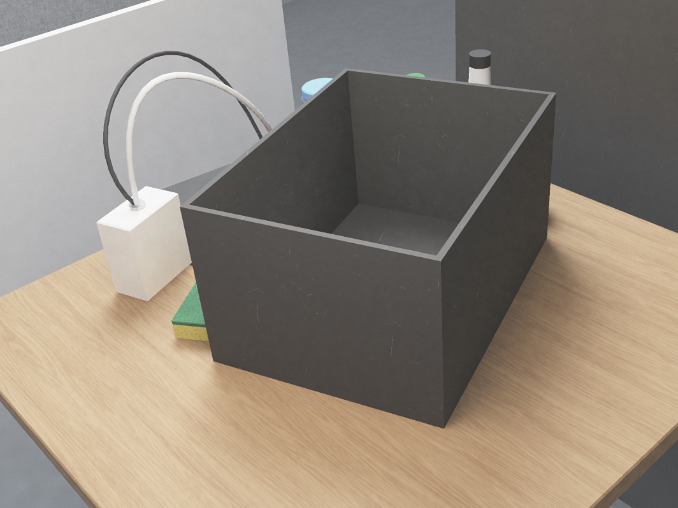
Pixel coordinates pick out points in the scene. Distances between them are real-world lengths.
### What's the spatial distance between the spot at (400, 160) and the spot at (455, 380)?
421 millimetres.

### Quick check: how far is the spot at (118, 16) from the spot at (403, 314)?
887 millimetres.

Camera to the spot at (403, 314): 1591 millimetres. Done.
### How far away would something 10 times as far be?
15910 millimetres.

